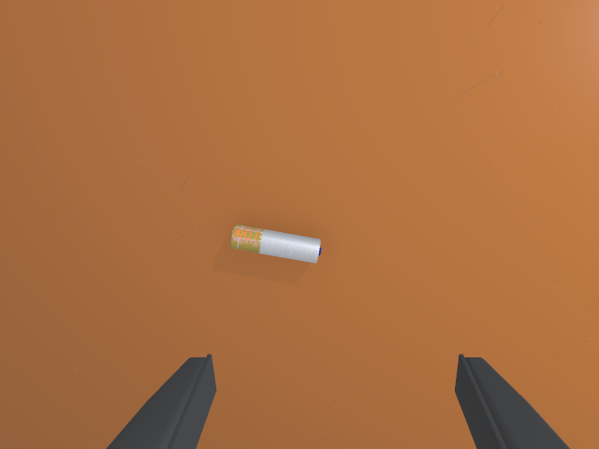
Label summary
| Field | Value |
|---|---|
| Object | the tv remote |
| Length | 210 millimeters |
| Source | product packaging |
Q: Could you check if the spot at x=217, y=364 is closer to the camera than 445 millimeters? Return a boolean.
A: True
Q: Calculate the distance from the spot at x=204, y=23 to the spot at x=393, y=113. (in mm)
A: 105 millimeters
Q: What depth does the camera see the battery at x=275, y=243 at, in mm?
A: 231 millimeters
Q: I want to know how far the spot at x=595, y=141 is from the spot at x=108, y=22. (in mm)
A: 259 millimeters
